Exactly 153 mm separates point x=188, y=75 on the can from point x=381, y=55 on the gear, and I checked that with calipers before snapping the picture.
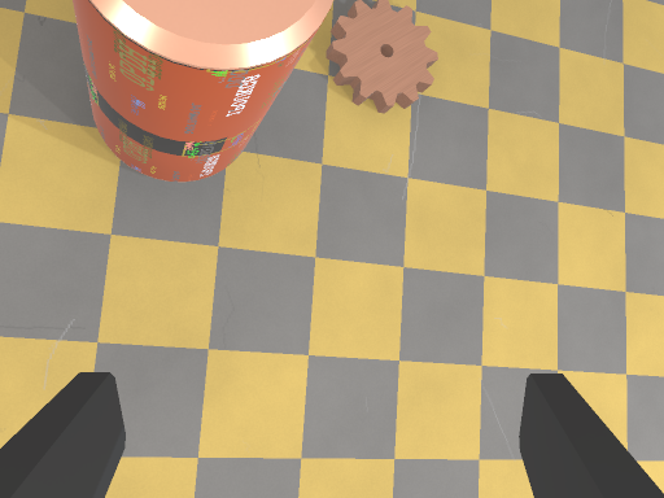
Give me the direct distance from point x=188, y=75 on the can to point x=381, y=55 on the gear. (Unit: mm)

It's 153 mm.

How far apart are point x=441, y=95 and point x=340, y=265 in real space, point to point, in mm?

101 mm

